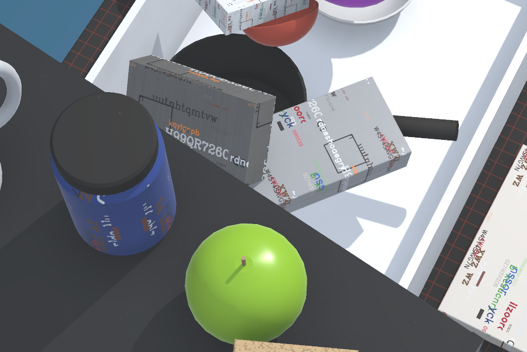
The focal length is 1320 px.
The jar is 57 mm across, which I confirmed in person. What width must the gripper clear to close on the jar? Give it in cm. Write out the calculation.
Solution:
Physical size ≈ 5.7 cm (from the question)
Answer: 5.7 cm
